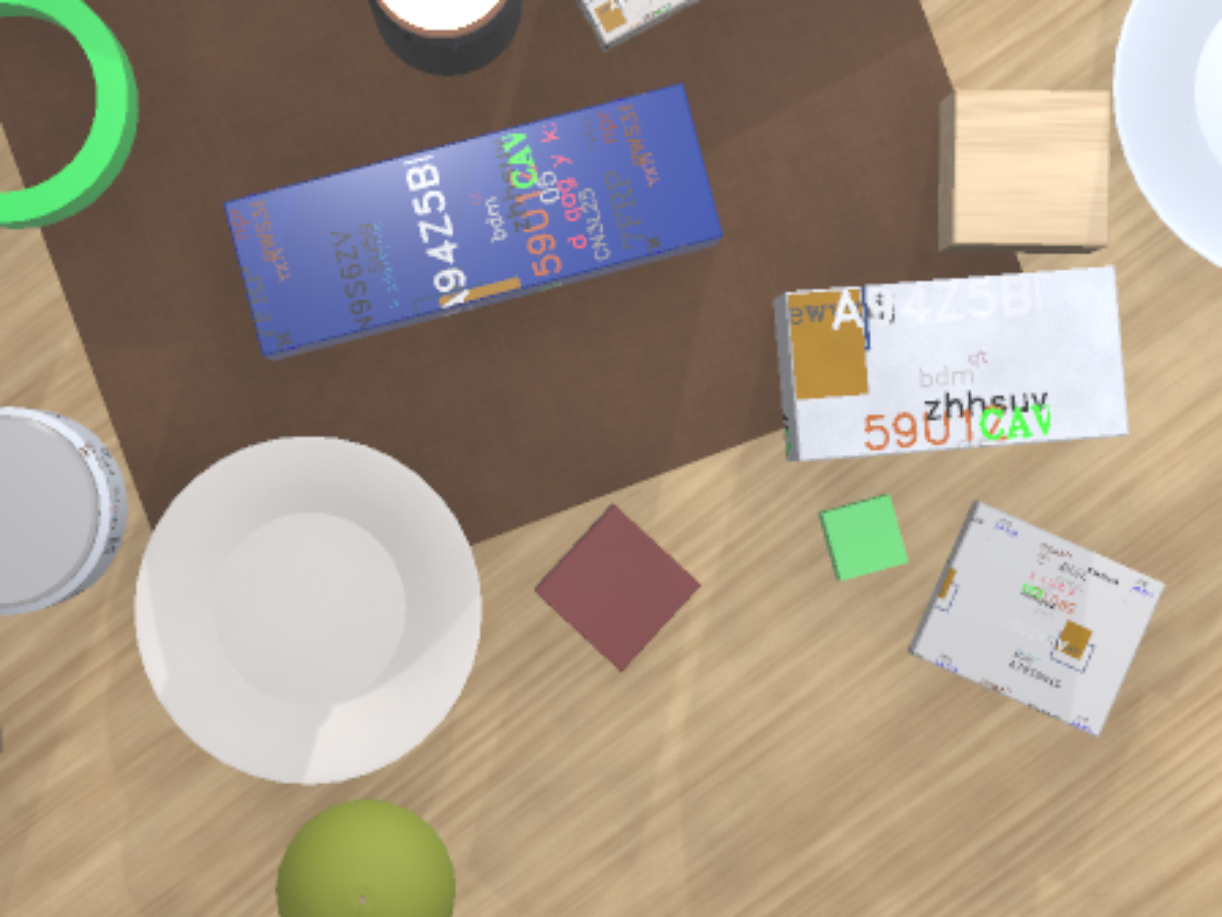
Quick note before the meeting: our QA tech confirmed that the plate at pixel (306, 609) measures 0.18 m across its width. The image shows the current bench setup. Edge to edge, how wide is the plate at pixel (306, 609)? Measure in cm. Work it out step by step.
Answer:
Real size = 18.0 cm (your figure)
Answer: 18.0 cm
